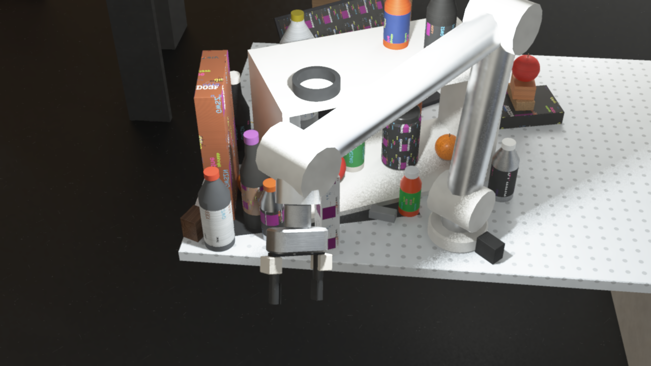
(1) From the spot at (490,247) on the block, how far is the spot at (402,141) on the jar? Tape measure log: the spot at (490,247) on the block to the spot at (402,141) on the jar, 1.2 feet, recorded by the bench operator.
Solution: 1.2 feet
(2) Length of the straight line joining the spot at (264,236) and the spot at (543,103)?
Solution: 3 feet
